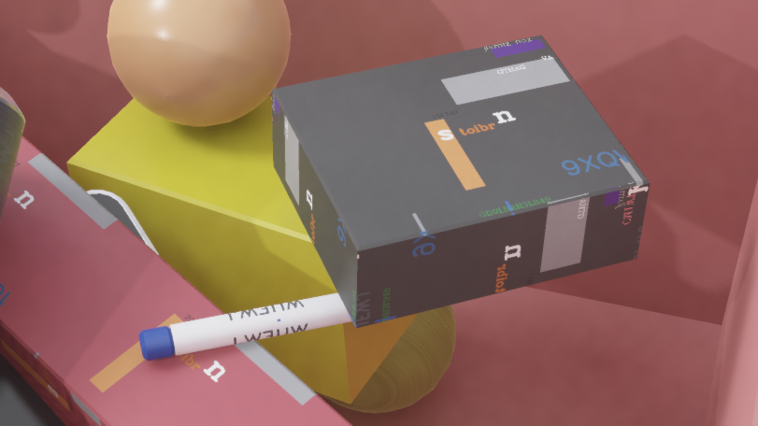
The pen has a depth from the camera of 471mm.
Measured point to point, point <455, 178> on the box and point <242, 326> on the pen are 70mm apart.
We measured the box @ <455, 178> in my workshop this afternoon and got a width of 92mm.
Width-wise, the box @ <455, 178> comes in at 92mm.
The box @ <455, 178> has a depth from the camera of 470mm.
